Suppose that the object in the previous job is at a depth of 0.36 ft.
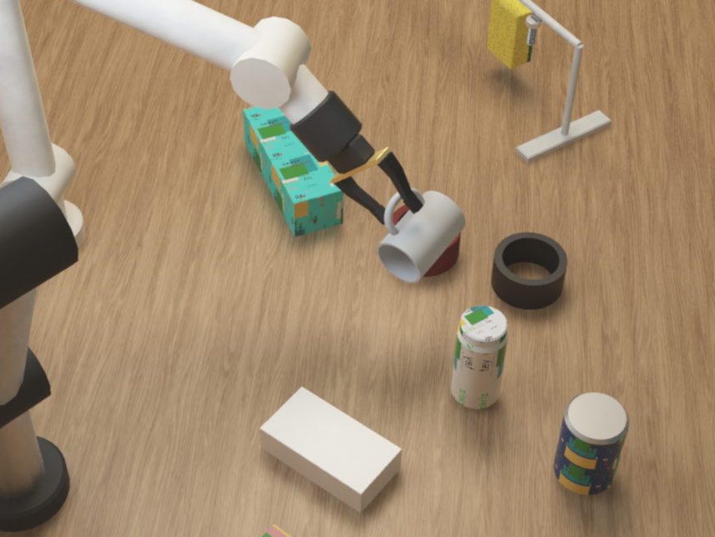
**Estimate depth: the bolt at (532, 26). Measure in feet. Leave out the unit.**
6.3

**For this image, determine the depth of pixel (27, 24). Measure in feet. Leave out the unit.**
7.1

